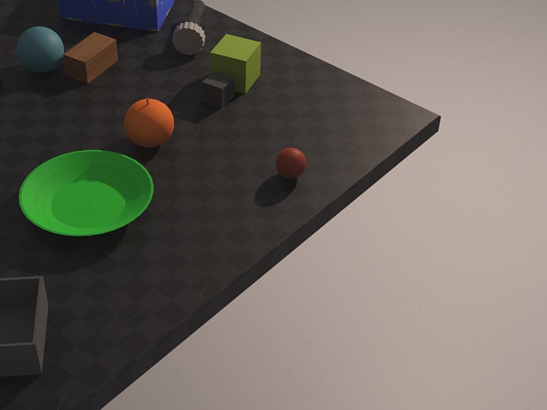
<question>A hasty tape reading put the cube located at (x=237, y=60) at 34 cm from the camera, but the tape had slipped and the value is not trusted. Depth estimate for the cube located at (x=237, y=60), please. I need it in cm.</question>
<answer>132.8 cm</answer>
